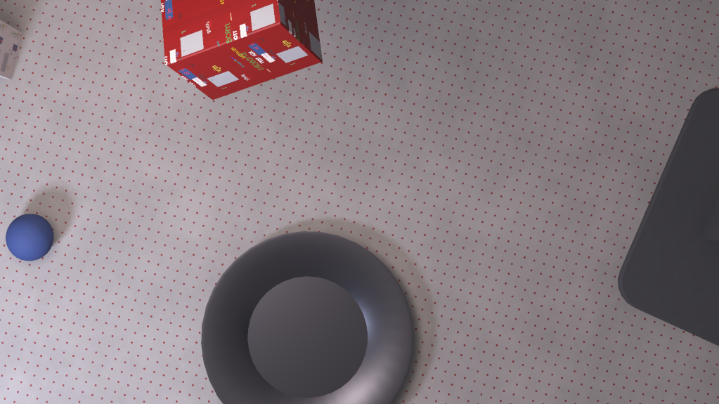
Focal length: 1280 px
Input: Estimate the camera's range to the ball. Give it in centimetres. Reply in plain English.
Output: The depth of the ball is 114.5 cm.
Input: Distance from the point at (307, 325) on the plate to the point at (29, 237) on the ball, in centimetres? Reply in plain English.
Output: Straight-line distance, the point at (29, 237) on the ball to the point at (307, 325) on the plate: 26.3 cm.
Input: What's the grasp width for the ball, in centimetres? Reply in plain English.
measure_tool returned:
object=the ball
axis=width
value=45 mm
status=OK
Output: The ball has a width of 4.5 cm.
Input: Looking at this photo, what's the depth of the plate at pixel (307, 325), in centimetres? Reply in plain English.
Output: In camera coordinates, the plate at pixel (307, 325) has a depth of 126.5 cm.
